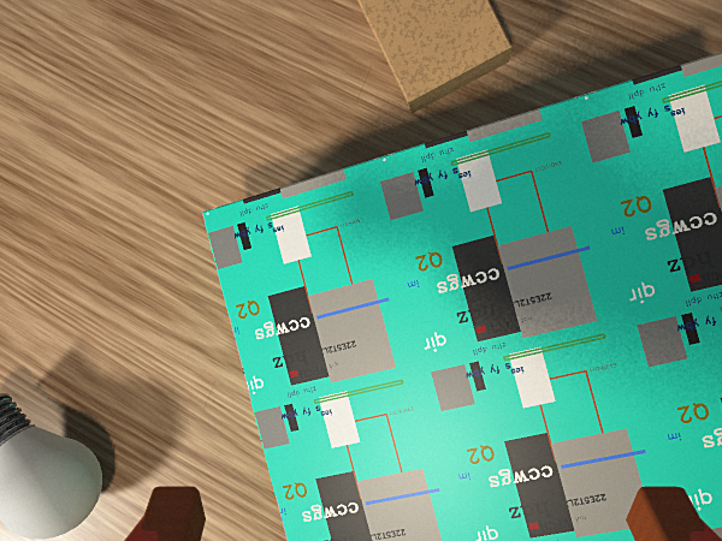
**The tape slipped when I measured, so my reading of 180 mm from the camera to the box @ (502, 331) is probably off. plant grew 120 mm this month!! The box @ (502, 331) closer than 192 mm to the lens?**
No

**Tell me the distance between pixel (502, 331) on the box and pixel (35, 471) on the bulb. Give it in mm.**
Pixel (502, 331) on the box and pixel (35, 471) on the bulb are 242 mm apart.

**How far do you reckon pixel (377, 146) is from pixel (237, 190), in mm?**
Pixel (377, 146) and pixel (237, 190) are 80 mm apart.

